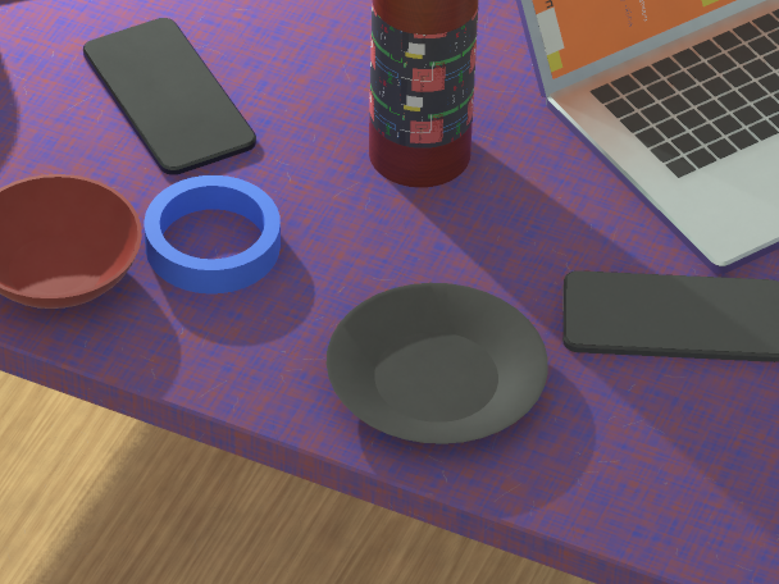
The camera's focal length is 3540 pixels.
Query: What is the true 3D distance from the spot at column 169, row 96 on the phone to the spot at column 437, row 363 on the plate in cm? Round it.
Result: about 33 cm
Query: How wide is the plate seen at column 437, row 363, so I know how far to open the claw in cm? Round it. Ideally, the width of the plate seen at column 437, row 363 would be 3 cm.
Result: about 15 cm
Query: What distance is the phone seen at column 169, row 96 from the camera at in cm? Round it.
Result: about 268 cm
